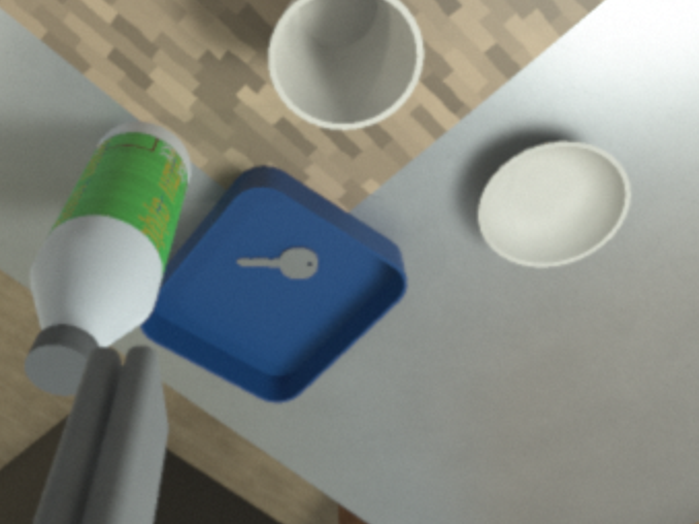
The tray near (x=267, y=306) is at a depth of 518 millimeters.
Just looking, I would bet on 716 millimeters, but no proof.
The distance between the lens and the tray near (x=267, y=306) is 518 millimeters.
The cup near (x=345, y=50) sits 397 millimeters from the camera.
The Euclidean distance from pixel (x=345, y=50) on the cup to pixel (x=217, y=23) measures 77 millimeters.
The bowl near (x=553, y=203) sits 477 millimeters from the camera.
